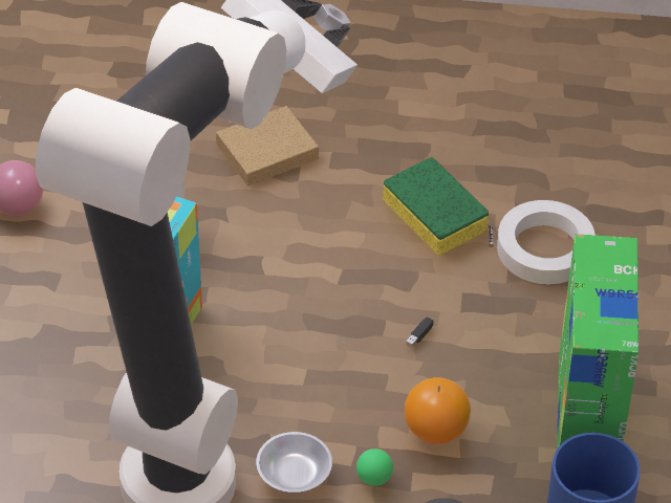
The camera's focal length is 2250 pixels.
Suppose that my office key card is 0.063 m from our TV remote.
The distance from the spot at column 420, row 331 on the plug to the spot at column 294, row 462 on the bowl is 0.23 m.
